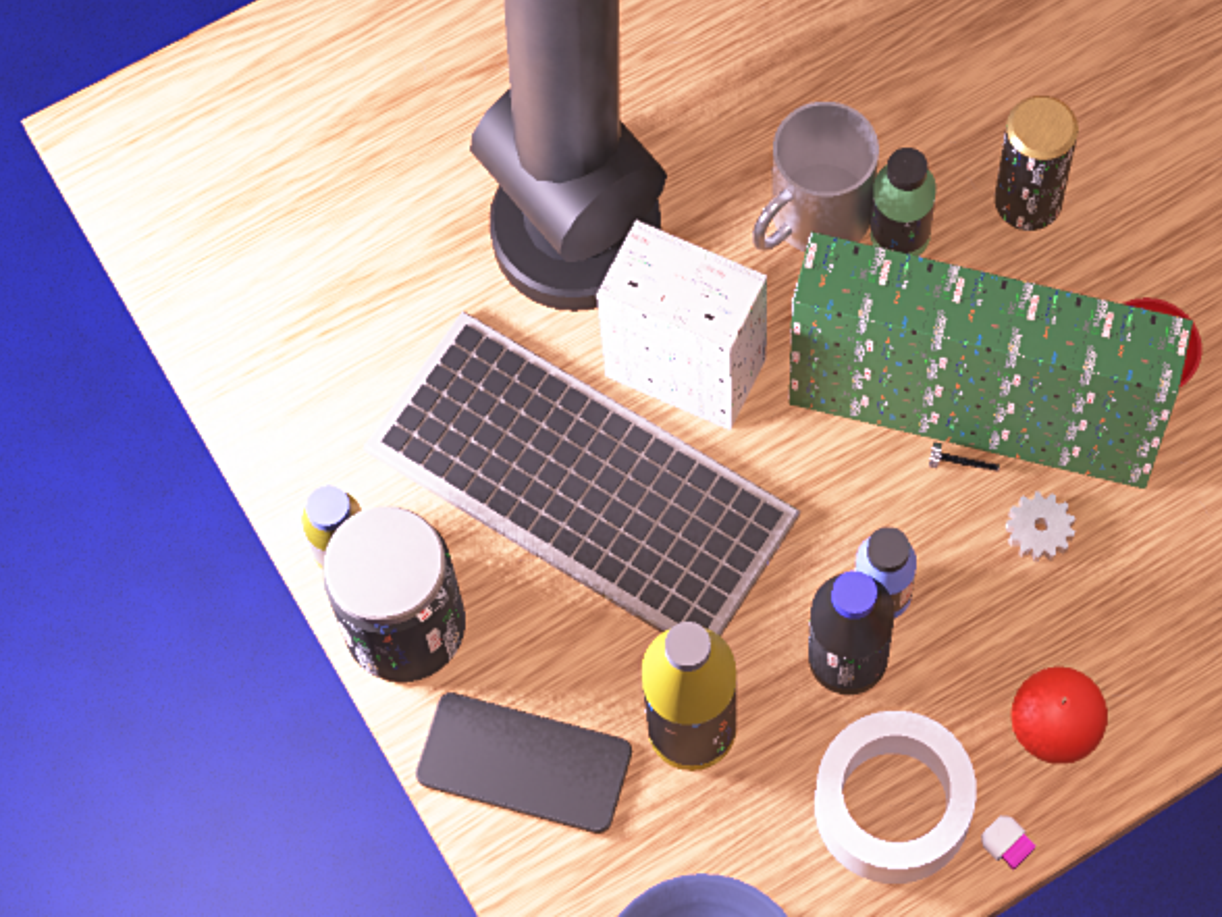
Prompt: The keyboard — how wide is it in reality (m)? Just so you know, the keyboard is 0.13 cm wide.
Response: It looks closer to 0.13 meters, so I'd double-check that 0.13 cm.

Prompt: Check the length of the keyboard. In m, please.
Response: 0.3 meters.

